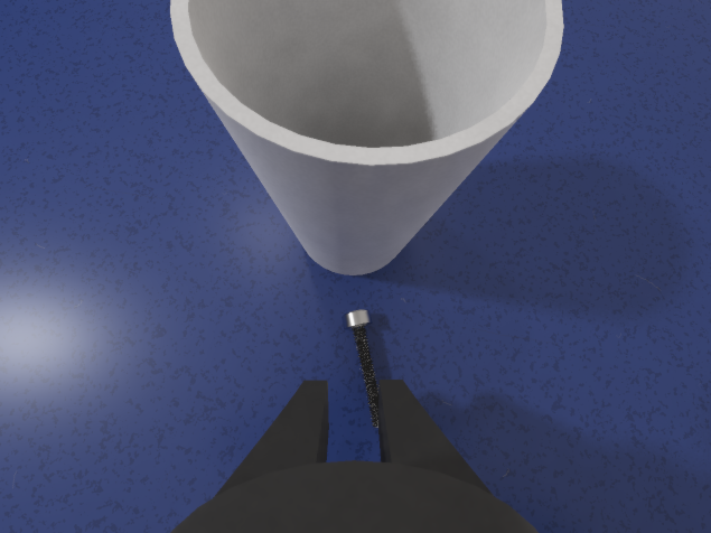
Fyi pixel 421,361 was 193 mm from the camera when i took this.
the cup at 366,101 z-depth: 167 mm.
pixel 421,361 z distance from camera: 193 mm.
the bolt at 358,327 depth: 187 mm.
